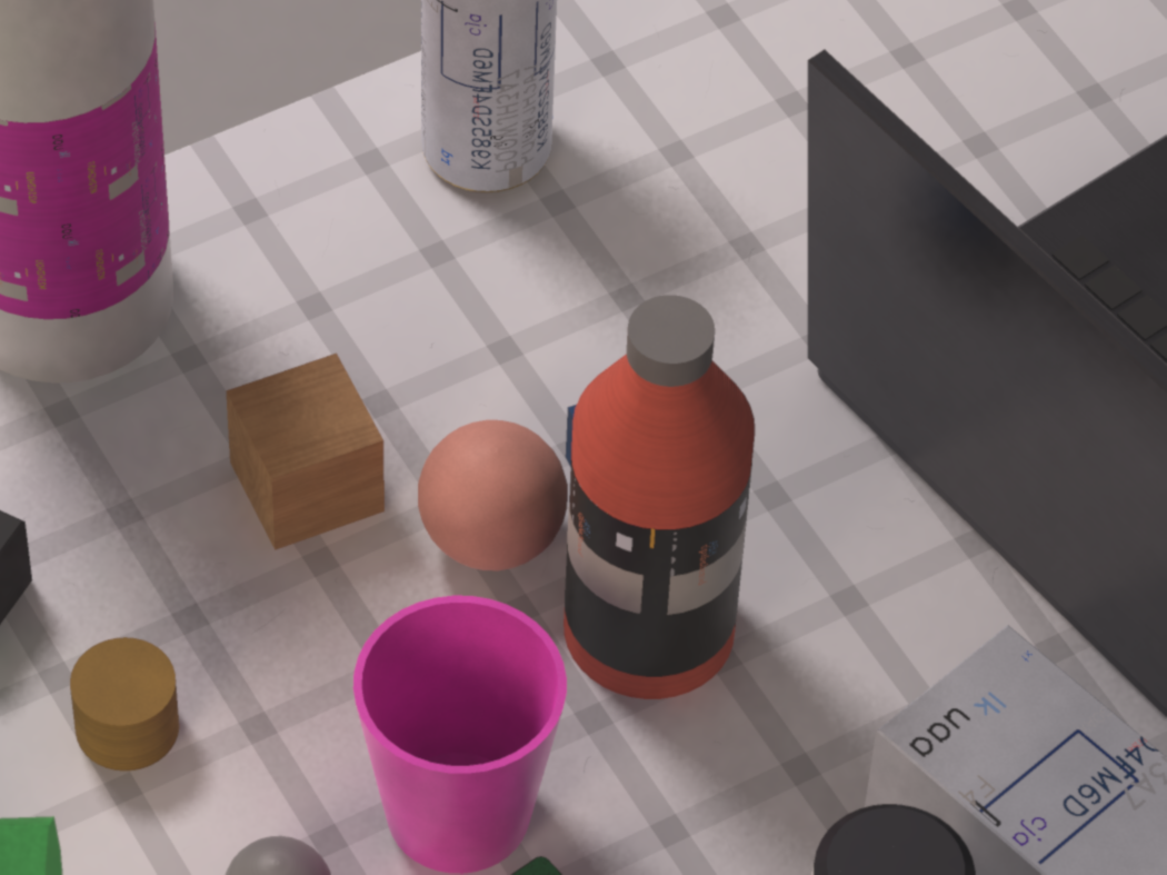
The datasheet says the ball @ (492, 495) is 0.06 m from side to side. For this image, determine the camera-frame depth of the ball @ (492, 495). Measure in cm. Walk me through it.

True size = 6.0 cm (given)
Opposite edges: (418, 495), (567, 495)
Size in pixels = 567 - 418 = 149 px
Focal length ≈ 4400 px
Distance from the camera = focal length * true size / size in pixels = 4400 * 6.0 / 149 = 177.2 cm
